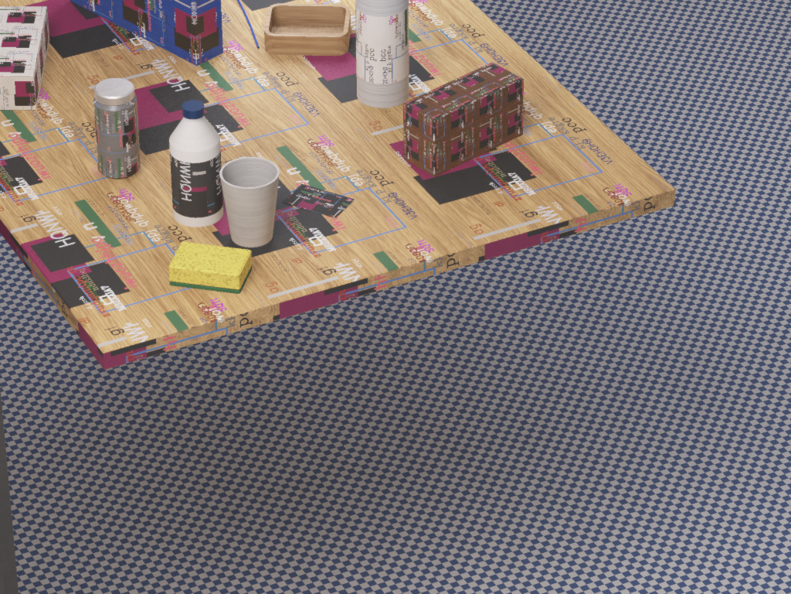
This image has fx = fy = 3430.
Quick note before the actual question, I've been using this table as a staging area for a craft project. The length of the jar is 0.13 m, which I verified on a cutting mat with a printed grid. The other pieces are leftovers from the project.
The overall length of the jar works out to 0.13 m.
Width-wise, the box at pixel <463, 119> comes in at 0.1 m.
